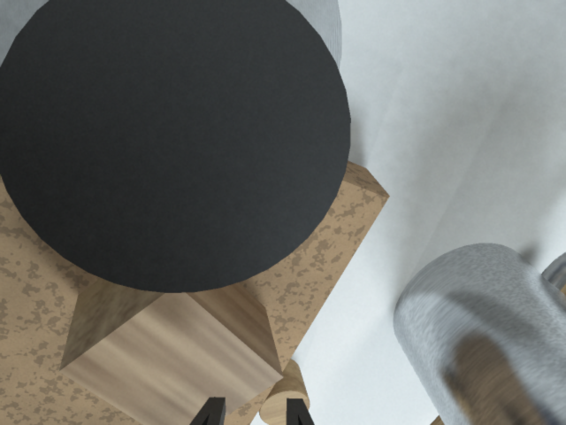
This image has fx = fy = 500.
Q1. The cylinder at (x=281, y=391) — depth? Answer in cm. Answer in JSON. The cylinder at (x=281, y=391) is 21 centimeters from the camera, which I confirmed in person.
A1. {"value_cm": 21}

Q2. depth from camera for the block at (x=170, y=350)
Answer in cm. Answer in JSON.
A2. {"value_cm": 13.8}

